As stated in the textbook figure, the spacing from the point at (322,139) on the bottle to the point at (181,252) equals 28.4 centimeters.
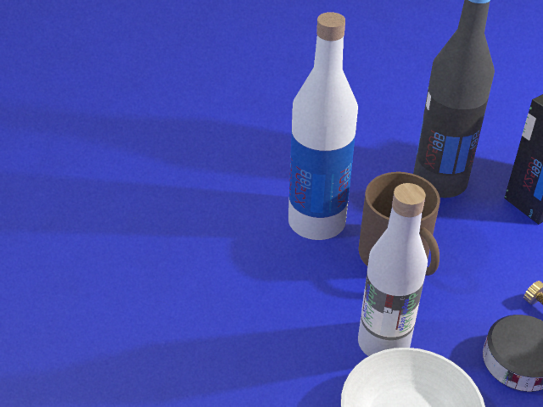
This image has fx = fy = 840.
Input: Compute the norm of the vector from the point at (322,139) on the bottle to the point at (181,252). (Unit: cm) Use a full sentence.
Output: Measured point to point, the point at (322,139) on the bottle and the point at (181,252) are 28.4cm apart.
